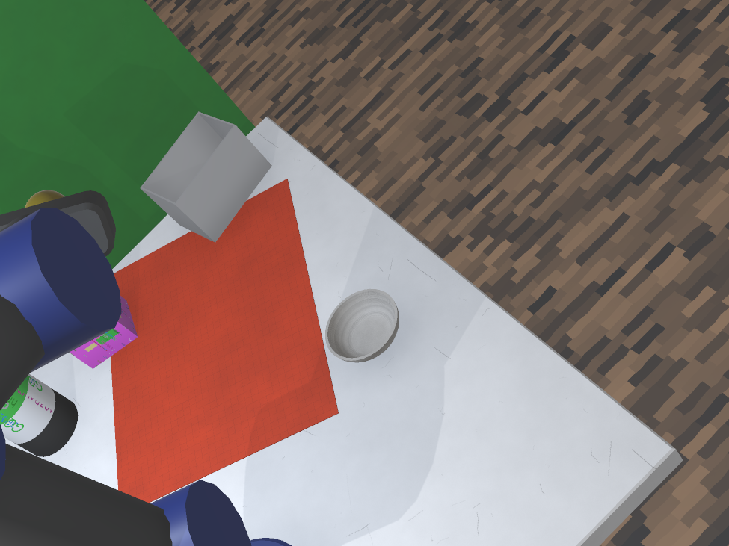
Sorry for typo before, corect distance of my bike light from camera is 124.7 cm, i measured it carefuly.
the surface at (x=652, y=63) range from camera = 197.5 cm
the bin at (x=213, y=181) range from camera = 129.5 cm
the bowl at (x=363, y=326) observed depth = 113.9 cm
